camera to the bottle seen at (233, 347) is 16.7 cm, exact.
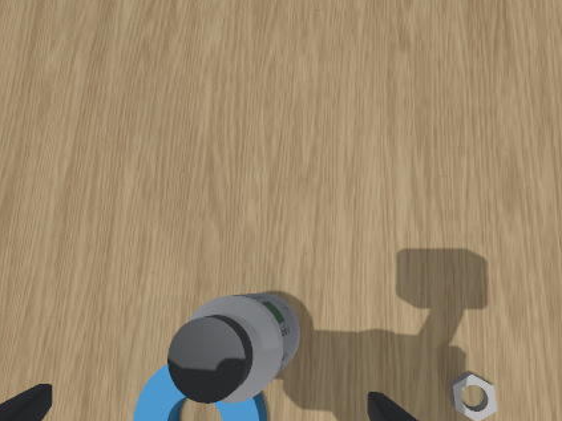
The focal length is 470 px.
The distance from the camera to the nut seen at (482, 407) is 23.8 cm.
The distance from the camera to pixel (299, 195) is 27.4 cm.
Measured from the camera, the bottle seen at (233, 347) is 16.7 cm away.
